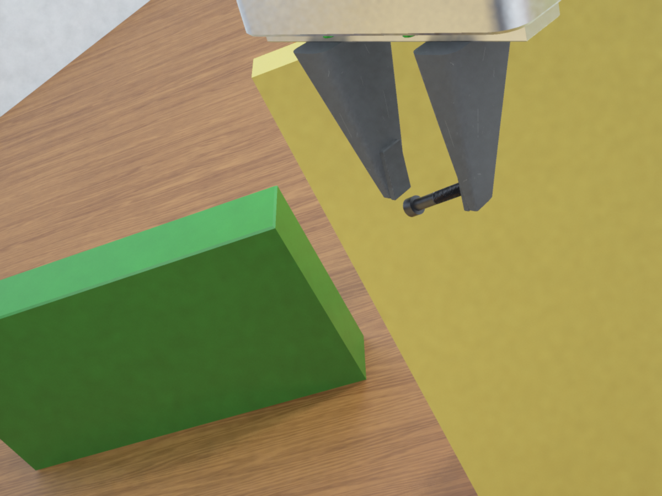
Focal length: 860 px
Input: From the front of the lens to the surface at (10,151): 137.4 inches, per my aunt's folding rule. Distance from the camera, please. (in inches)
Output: 137.4 inches.
